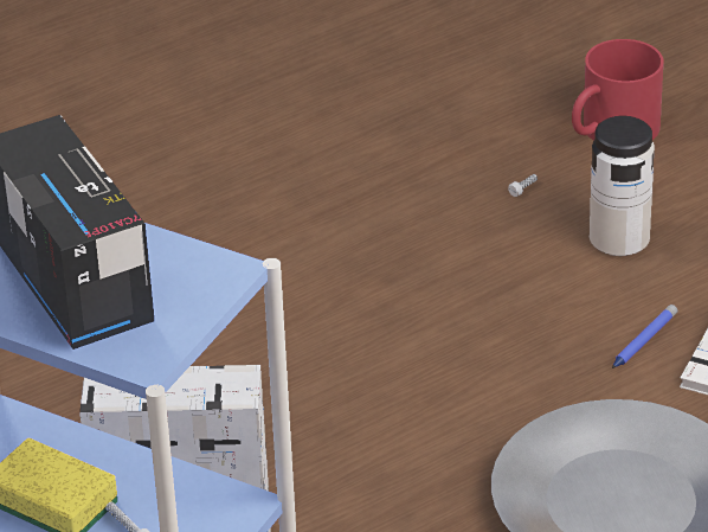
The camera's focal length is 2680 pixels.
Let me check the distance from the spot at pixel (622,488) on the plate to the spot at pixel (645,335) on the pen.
about 0.7 feet
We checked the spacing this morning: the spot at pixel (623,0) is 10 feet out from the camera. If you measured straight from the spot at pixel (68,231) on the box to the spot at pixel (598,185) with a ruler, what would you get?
about 3 feet
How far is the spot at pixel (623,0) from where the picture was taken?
10 feet
